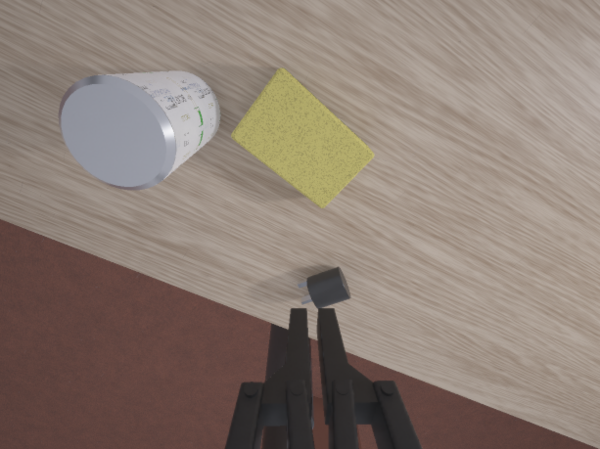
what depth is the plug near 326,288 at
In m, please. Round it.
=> 0.34 m
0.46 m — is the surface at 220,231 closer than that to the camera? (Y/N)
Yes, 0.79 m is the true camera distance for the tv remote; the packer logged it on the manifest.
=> Y
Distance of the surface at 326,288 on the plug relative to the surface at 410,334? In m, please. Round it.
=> 0.17 m
